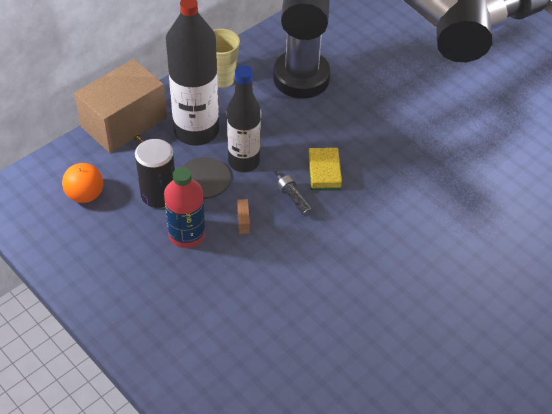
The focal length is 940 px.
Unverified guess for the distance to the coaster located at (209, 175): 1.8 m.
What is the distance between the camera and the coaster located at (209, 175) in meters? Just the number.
1.76

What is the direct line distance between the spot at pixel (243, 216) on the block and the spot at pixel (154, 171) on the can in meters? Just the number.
0.18

